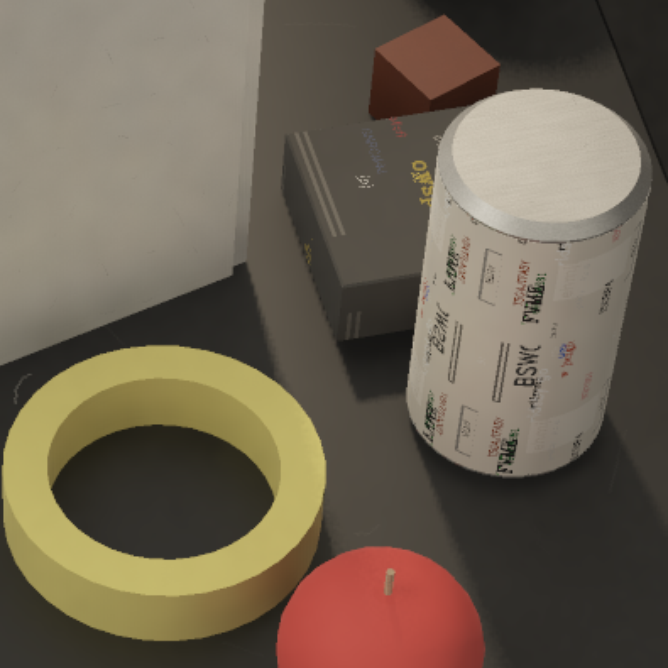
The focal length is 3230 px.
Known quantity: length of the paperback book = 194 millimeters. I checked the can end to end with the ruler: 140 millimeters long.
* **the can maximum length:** 140 millimeters
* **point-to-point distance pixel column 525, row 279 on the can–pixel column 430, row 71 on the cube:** 189 millimeters
